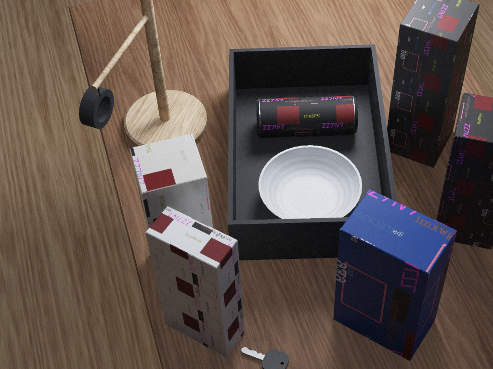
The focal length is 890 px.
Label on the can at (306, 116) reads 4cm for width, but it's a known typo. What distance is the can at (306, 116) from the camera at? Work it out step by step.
Real size ≈ 5.2 cm
Opposite edges: (306, 97), (307, 136)
Apparent size = √((307 - 306)² + (136 - 97)²) = 39 px
Distance from the camera = focal length · real size / apparent size = 890 · 5.2 / 39 = 118.7 cm
